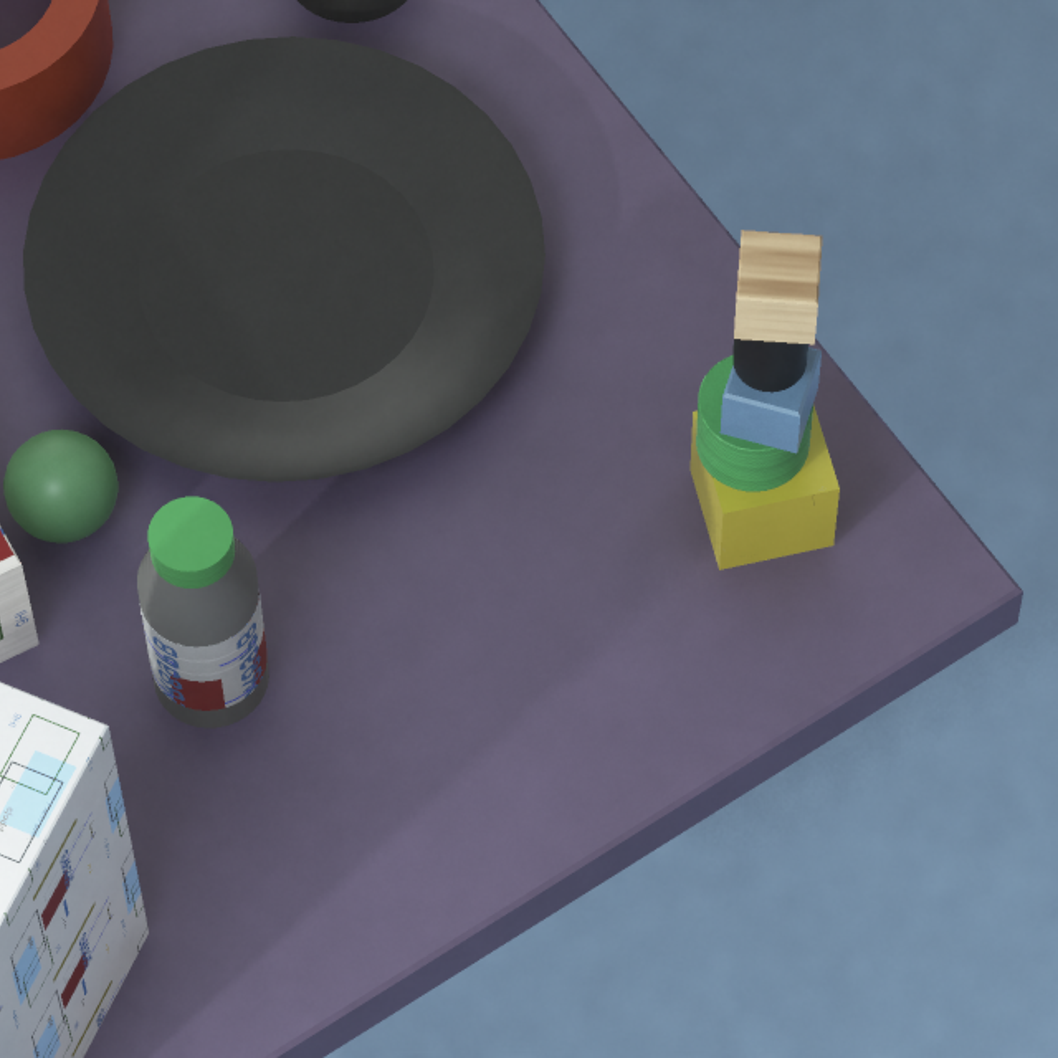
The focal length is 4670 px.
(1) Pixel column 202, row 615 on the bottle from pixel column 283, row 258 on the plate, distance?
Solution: Around 0.22 meters
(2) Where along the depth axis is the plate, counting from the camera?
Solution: Around 1.83 meters
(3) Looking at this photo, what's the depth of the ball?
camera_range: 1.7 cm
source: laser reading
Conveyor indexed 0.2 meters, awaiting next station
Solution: It looks closer to 1.74 meters, so I'd double-check that 1.7 cm.
